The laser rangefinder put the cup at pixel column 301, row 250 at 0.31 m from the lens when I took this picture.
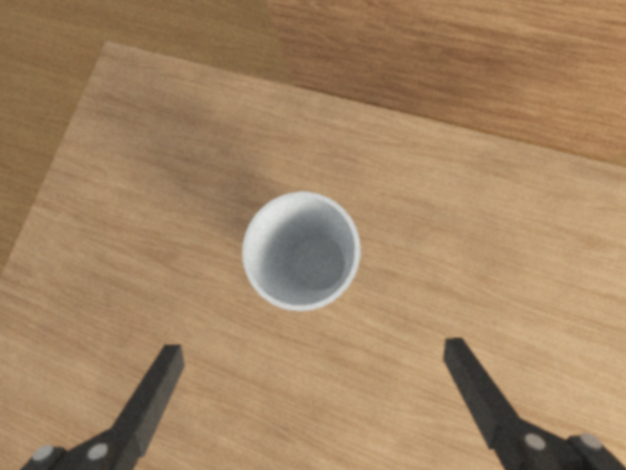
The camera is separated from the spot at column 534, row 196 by 0.3 m.
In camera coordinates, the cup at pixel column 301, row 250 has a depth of 0.31 m.
